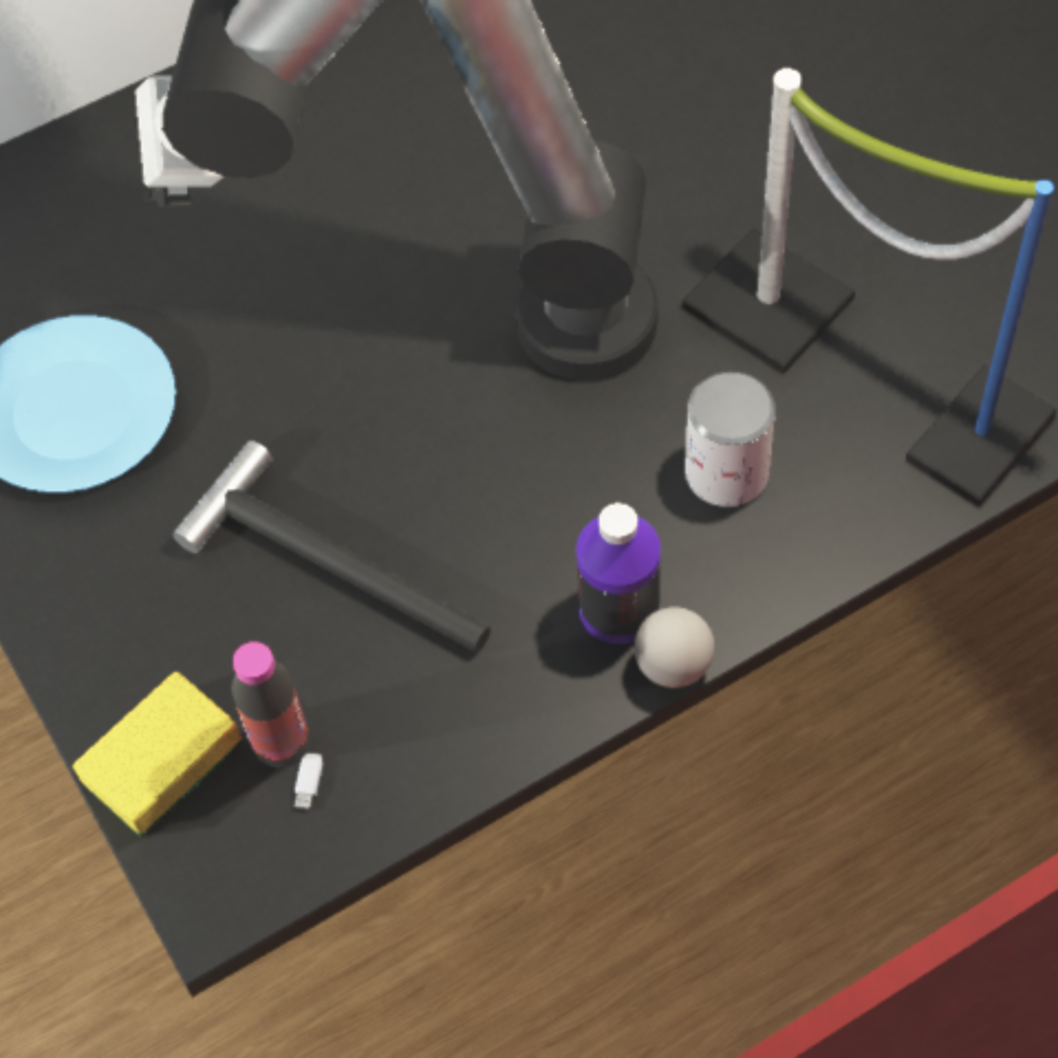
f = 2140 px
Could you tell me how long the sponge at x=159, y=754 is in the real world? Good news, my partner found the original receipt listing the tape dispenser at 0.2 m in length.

0.12 m

